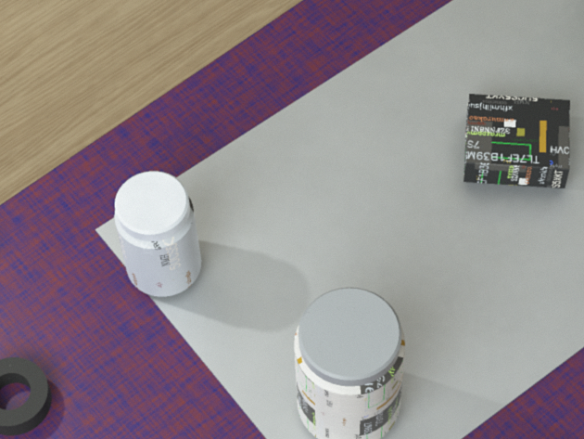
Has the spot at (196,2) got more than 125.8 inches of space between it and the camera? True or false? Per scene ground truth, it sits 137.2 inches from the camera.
True.
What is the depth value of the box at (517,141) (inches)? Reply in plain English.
That's 70.7 inches.
